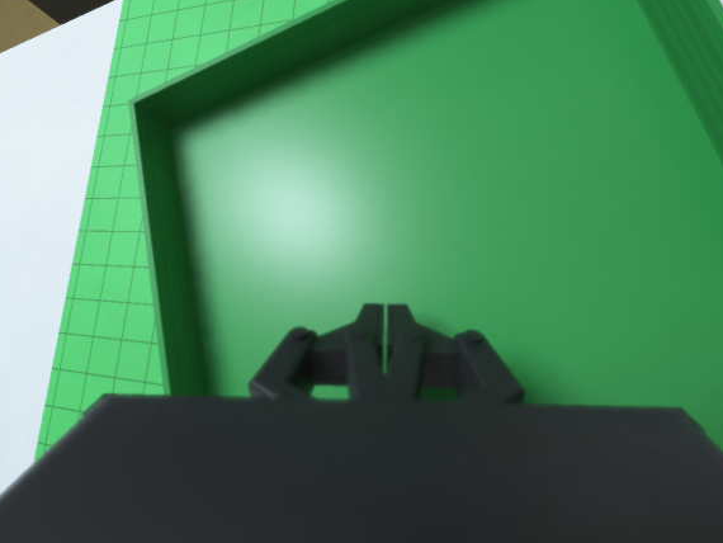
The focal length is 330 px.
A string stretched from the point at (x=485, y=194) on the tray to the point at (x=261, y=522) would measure 10.9 centimeters.
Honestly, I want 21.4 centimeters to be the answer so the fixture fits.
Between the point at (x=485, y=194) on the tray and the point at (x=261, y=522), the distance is 10.9 centimeters.
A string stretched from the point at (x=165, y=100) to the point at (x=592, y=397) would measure 19.4 centimeters.
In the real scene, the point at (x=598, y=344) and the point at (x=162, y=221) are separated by 16.3 centimeters, point to point.
